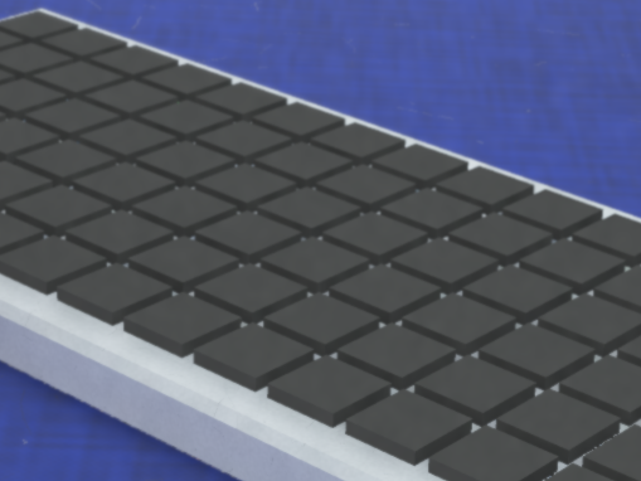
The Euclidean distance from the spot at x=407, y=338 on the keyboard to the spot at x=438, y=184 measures 8 centimetres.
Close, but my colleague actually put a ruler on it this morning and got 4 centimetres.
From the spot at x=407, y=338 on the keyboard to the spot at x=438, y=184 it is 4 centimetres.
